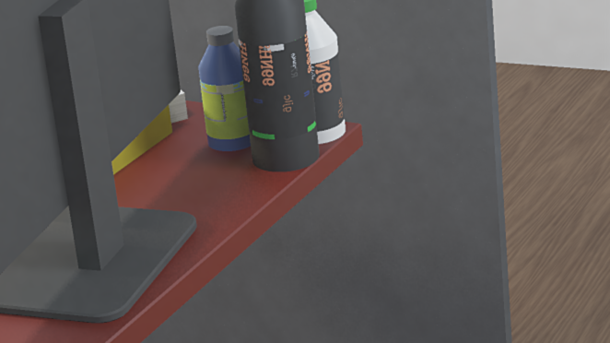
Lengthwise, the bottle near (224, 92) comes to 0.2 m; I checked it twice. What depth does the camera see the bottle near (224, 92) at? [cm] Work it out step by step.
True size = 20.0 cm (as stated)
Opposite edges: (215, 27), (229, 151)
Size in the image = sqrt((229 - 215)^2 + (151 - 27)^2) = 125 px
Focal length: about 1730 px
Distance = focal length * true size / size in the image = 1730 * 20.0 / 125 = 276.8 cm
